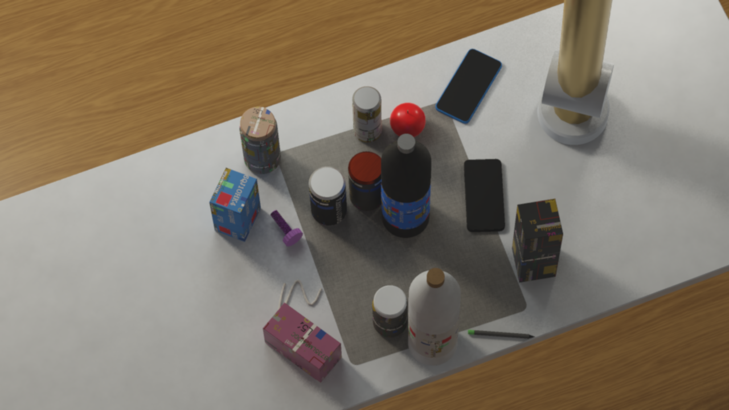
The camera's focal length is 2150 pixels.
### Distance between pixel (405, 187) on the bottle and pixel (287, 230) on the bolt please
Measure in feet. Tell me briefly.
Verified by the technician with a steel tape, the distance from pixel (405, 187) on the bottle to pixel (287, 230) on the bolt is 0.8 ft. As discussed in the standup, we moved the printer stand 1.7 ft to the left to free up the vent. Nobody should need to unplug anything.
Straight line: 0.8 ft.

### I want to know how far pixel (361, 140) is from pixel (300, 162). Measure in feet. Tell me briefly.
Straight line: 0.3 ft.

